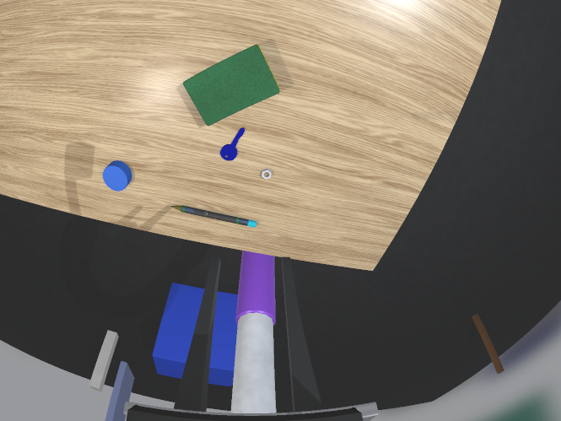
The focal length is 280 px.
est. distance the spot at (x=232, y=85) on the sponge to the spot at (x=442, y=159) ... 51 inches
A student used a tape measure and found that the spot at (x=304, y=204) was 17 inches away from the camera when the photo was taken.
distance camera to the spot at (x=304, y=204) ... 17 inches
